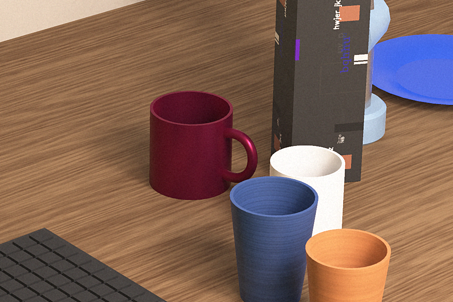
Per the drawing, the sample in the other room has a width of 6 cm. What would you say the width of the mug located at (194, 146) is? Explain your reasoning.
Depth ≈ 203.7 cm
Edges: (149, 145), (254, 145)
Span in the image = 254 − 149 = 105 px
Focal length ≈ 2090 px
Actual span = depth × span in the image ÷ focal length = 203.7 × 105 ÷ 2090 = 10.2 cm
